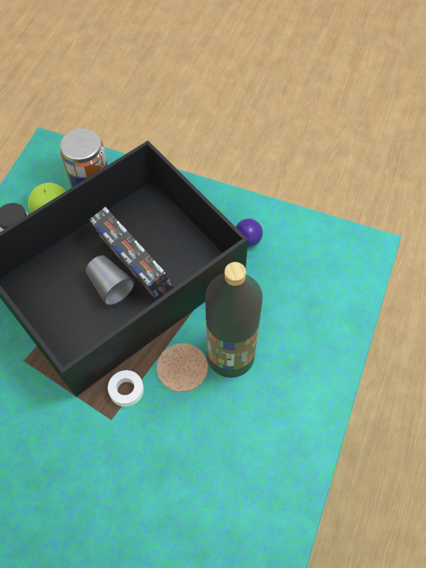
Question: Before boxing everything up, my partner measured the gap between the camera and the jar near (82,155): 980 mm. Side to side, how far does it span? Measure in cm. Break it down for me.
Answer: Depth = 98.0 cm (your figure)
Opposite edges: (63, 161), (104, 148)
Size in the image = sqrt((104 - 63)^2 + (161 - 148)^2) = 43 px
Focal length ≈ 660 px
True size = depth * size in the image / focal length = 98.0 * 43 / 660 = 6.4 cm
